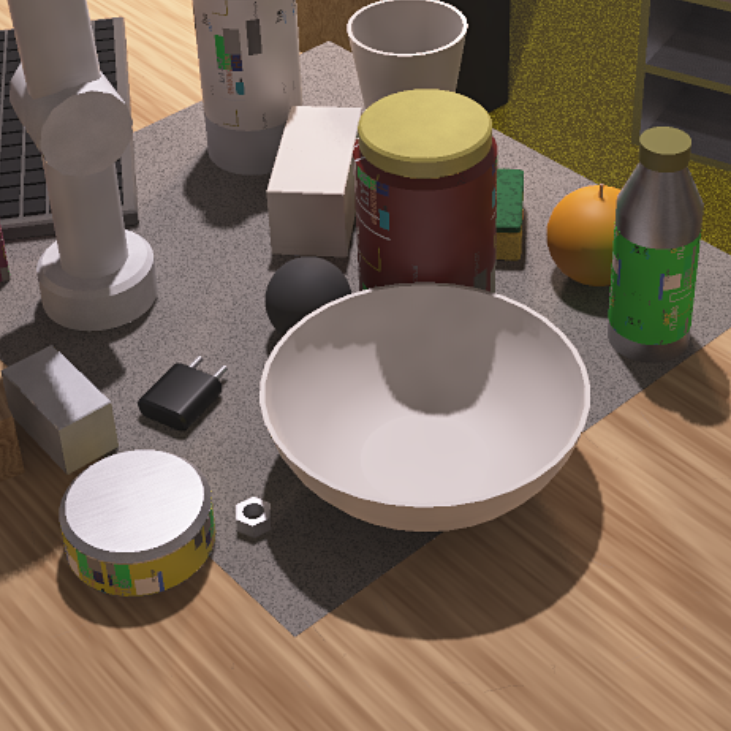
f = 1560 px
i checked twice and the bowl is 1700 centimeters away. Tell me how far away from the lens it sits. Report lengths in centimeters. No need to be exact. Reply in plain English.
1700 centimeters can't be right. It looks like about 96 centimeters.
